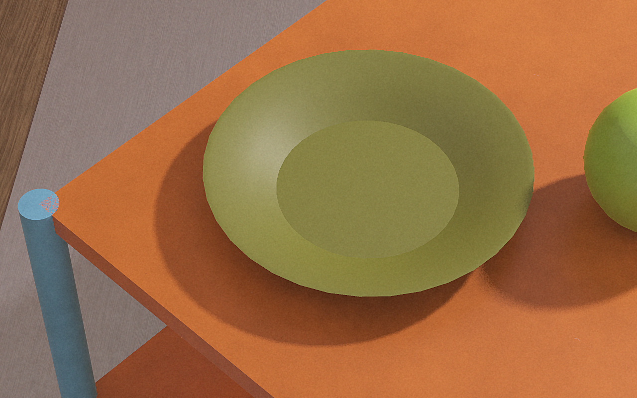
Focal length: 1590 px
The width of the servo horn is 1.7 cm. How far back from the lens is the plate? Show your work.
Physical span ≈ 15.6 cm
Edge pixels: (203, 173), (534, 173)
Span in pixels = 534 − 203 = 331 px
Distance from the camera = focal length × physical span ÷ span in pixels = 1590 × 15.6 ÷ 331 = 74.9 cm
